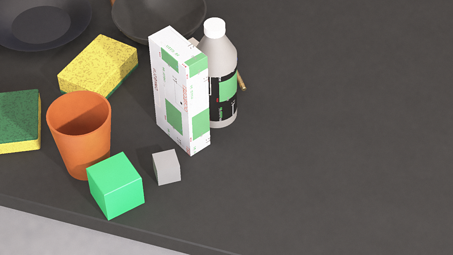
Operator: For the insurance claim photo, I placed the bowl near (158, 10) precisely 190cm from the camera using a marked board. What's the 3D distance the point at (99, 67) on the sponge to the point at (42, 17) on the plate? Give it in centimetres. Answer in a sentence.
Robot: I get 26.8 centimetres.
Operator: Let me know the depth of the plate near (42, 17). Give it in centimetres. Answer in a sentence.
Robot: The depth is 187.9 centimetres.
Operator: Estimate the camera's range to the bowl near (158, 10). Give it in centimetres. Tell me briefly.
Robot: 190 centimetres.
